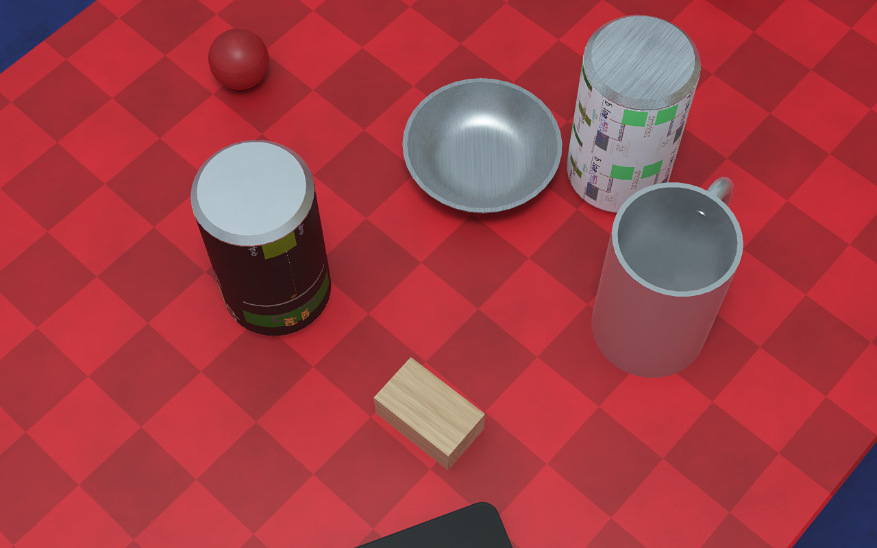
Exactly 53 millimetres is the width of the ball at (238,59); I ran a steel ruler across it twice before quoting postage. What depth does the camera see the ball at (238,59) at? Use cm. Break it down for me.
Actual span ≈ 5.3 cm (from the question)
Edges: (208, 59), (268, 59)
Span in pixels = 268 - 208 = 60 px
Focal length ≈ 1280 px
Depth = focal length * actual span / span in pixels = 1280 * 5.3 / 60 = 113.1 cm
